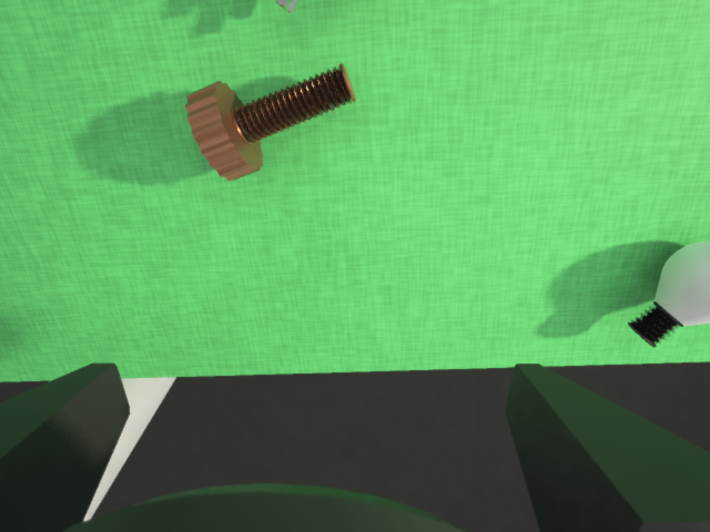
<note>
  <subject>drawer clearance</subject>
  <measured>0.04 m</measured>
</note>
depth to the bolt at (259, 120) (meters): 0.17
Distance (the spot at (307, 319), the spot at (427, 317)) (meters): 0.07
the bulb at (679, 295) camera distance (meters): 0.2
